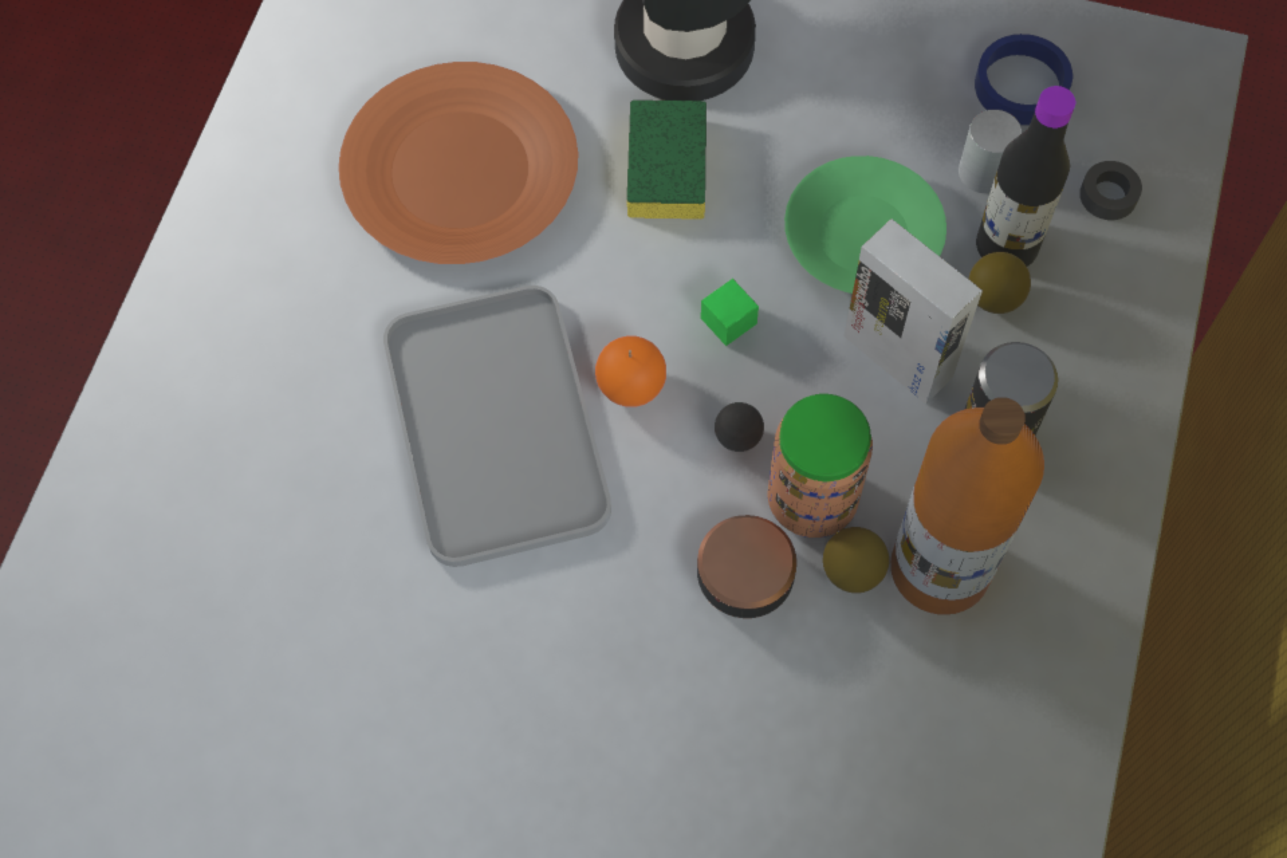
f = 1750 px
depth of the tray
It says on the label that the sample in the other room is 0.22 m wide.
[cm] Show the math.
Physical span: about 16.6 cm
Endpoints: (406, 446), (585, 403)
Span in pixels = sqrt((585 - 406)^2 + (446 - 403)^2) = 184 px
Distance from the camera = focal length * physical span / span in pixels = 1750 * 16.6 / 184 = 157.9 cm
